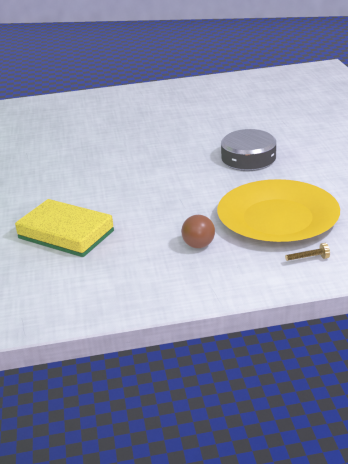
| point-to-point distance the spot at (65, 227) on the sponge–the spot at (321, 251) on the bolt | 32.5 centimeters |
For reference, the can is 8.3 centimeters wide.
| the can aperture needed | 8.3 centimeters |
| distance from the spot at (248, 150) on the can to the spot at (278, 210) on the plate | 13.4 centimeters |
